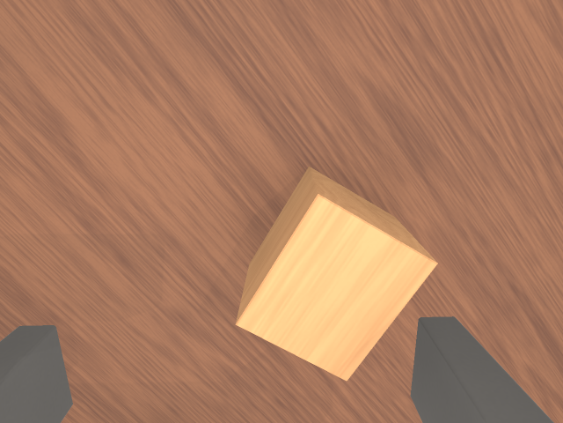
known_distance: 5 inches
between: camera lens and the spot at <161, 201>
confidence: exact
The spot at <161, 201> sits 5 inches from the camera.
